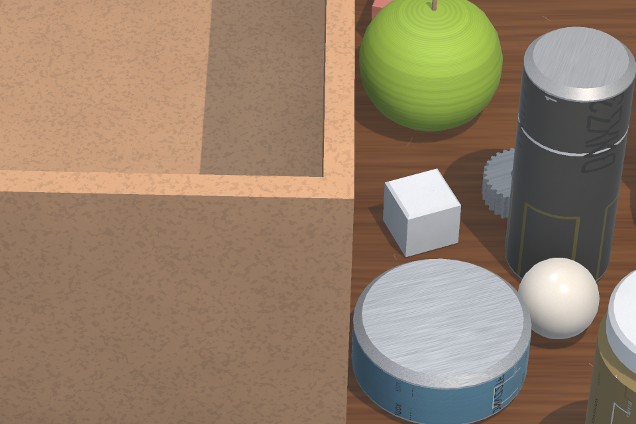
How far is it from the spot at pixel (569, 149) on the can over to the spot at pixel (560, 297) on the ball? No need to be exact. 3 inches
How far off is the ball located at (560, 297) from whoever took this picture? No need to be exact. 45 inches
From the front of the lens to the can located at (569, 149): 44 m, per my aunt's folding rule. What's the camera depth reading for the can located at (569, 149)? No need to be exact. About 44 inches, going by the photo. Is 44 m a typo?
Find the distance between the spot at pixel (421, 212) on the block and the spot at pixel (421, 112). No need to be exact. 3 inches
